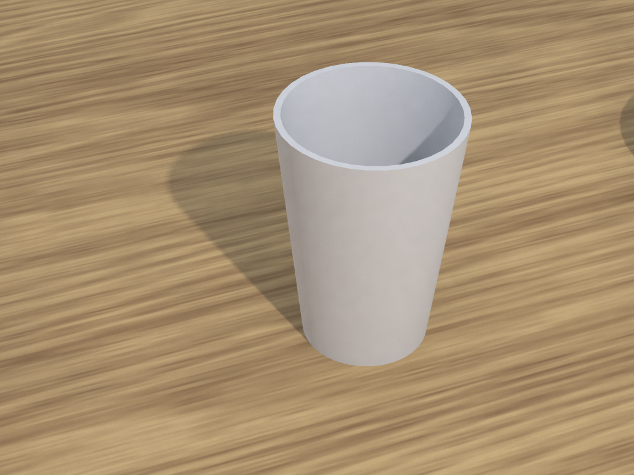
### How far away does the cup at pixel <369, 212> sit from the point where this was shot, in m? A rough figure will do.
Somewhere near 0.55 m.

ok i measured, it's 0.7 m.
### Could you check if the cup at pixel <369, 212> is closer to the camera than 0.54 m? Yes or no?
No

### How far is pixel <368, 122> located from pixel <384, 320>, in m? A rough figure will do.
It comes to 0.11 m.

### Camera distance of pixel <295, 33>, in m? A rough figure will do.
The camera is 1.08 m from pixel <295, 33>.

